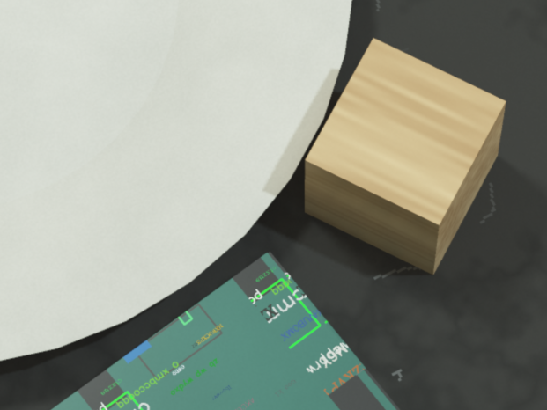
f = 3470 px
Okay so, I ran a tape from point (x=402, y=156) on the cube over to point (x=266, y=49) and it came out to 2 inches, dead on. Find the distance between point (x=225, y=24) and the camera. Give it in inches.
That's 31 inches.
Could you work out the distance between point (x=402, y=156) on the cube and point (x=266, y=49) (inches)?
2 inches, going by the figure you gave.
